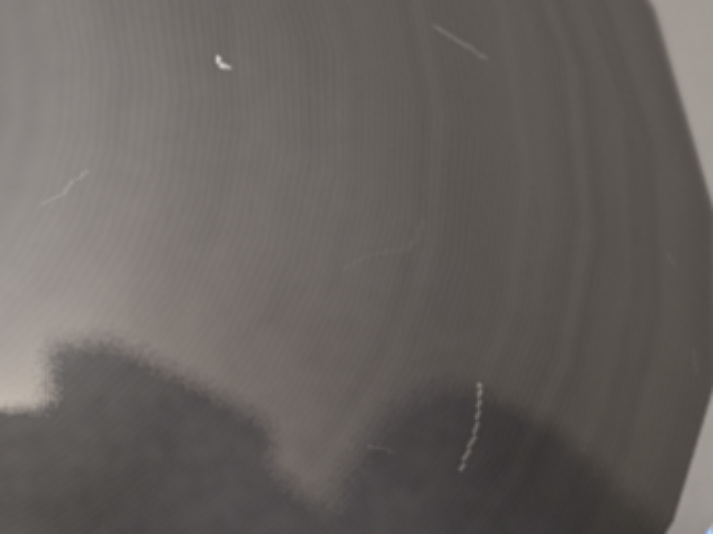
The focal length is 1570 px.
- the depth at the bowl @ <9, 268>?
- 152 mm
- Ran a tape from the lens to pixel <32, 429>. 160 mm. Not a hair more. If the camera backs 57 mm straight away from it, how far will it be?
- 217 mm
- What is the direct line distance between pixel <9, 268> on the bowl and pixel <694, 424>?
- 76 mm
